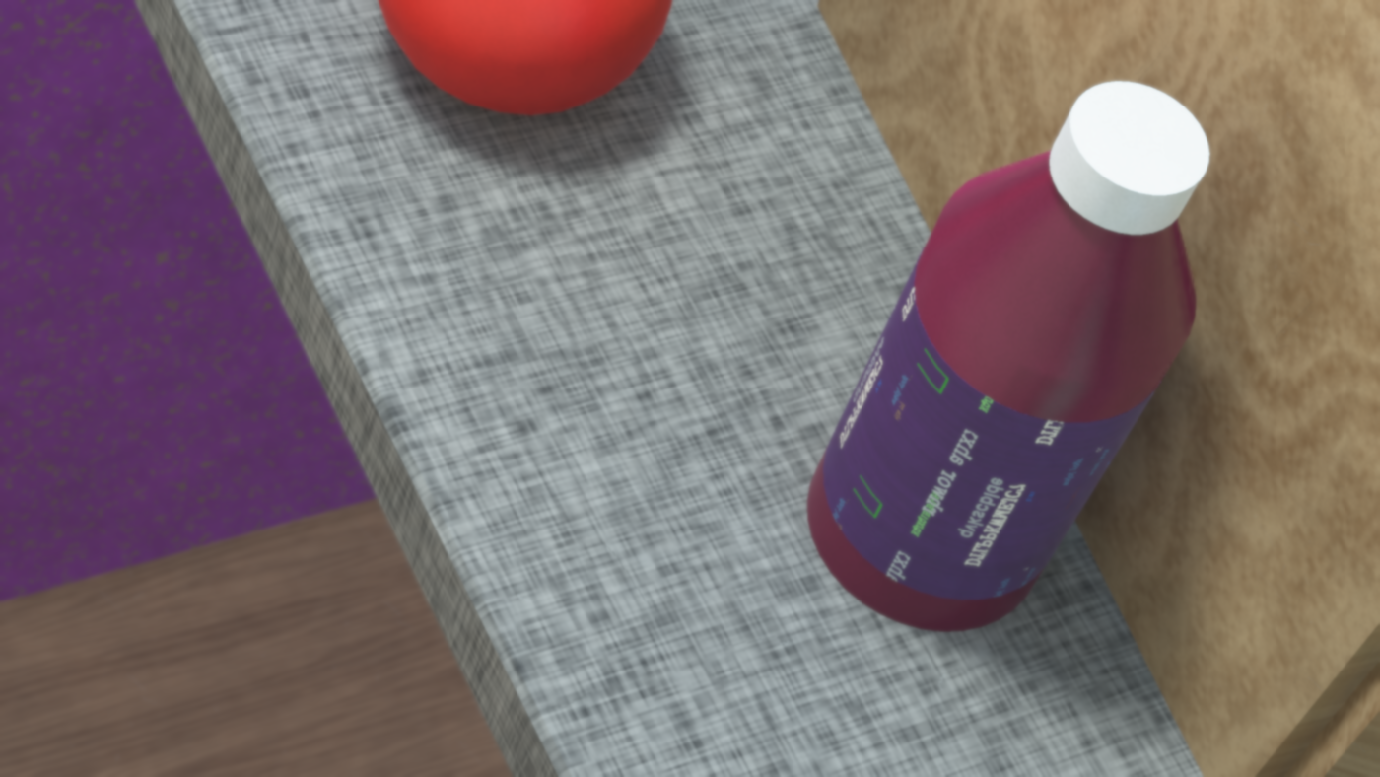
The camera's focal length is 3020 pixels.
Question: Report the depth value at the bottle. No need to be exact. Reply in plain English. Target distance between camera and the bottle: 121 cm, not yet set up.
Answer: The range from the camera to the bottle is 64 cm.

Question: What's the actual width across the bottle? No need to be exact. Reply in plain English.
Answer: The width of the bottle is 6 cm.

